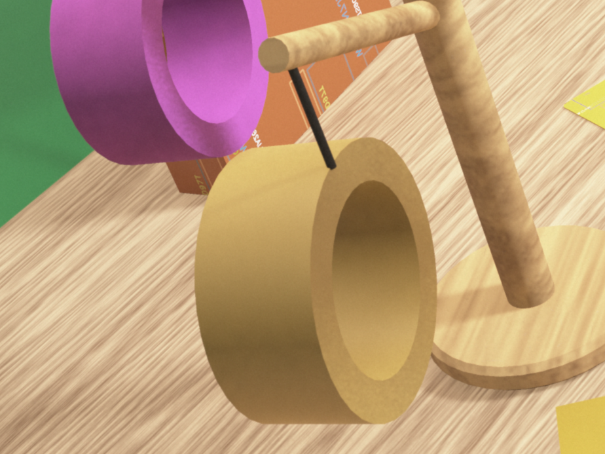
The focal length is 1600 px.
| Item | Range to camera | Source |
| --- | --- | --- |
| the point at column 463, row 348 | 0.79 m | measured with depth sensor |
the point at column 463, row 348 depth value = 0.79 m
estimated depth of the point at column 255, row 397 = 0.644 m
